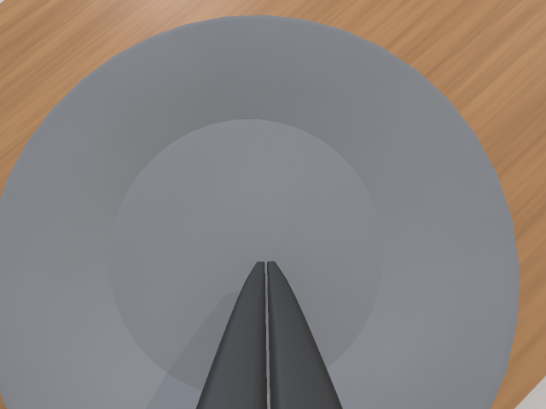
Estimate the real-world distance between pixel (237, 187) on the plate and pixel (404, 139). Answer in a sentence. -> The distance is about 8.4 cm.
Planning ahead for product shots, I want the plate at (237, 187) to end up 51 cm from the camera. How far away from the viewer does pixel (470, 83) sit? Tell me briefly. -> Maybe 17.3 cm.
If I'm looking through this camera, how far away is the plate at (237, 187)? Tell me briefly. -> Maybe 16.4 cm.
